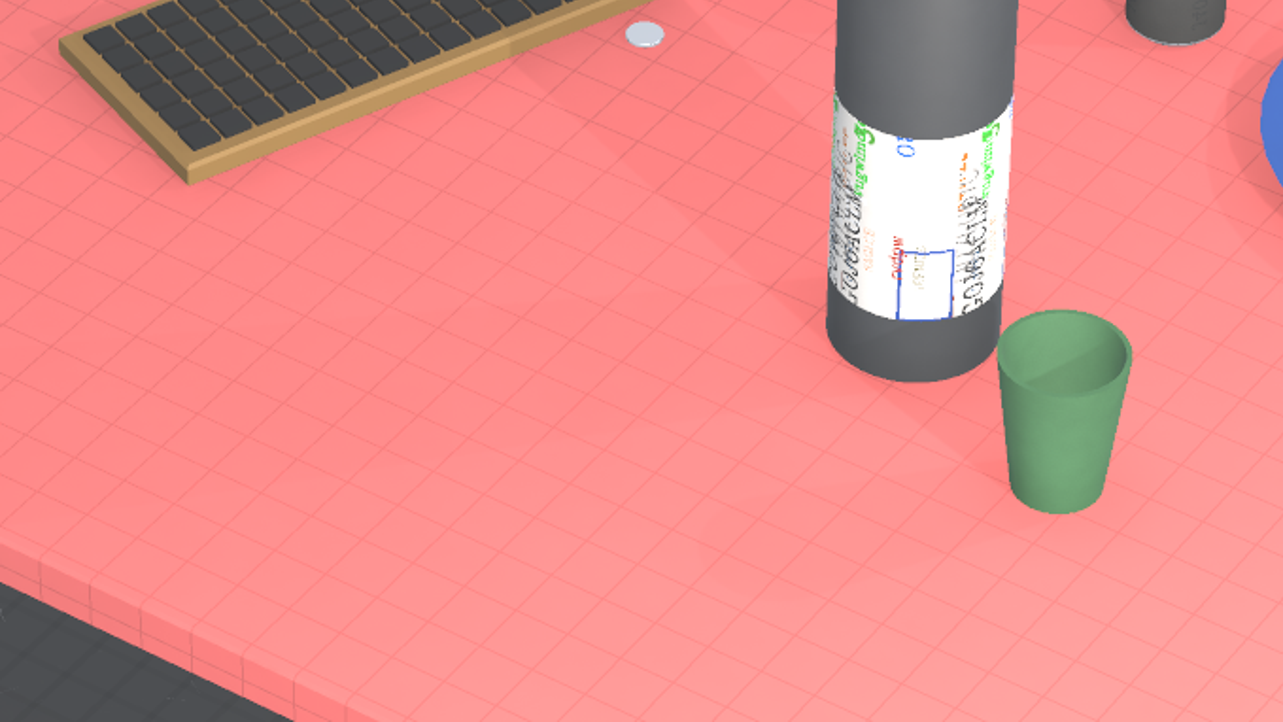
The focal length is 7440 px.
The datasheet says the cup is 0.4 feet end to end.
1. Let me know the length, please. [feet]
0.4 feet.
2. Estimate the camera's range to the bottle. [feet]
About 14.7 feet.
